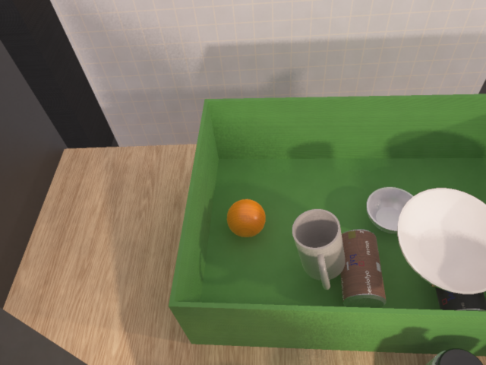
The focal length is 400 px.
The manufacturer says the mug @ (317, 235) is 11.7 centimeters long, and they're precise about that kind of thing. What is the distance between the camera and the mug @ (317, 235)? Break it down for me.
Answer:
Real span = 11.7 cm (given)
Endpoints: (310, 209), (330, 278)
Apparent span = √((330 - 310)² + (278 - 209)²) = 72 px
Distance from the camera = focal length × real span / apparent span = 400 × 11.7 / 72 = 65.0 cm
